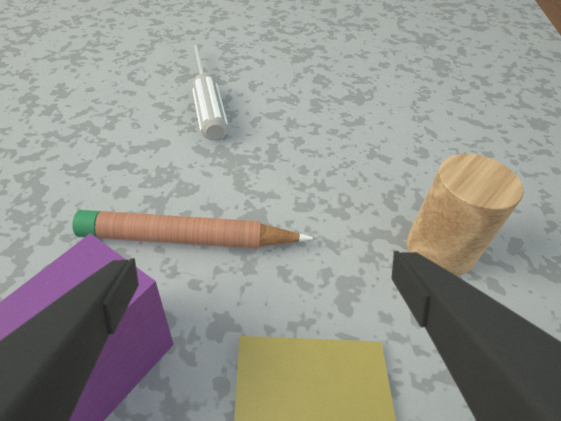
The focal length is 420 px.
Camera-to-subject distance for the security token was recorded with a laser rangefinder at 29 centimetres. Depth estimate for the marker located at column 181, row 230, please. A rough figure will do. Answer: 25 centimetres
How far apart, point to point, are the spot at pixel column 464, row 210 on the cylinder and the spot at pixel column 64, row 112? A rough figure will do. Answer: 32 centimetres
